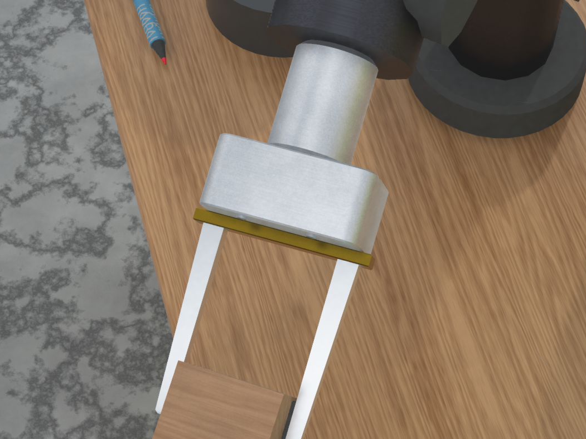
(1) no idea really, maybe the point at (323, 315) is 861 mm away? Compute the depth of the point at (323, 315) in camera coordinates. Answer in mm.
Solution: Roughly 689 mm.
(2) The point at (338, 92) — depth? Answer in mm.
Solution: Roughly 691 mm.
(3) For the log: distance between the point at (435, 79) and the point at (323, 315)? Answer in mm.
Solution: Roughly 361 mm.
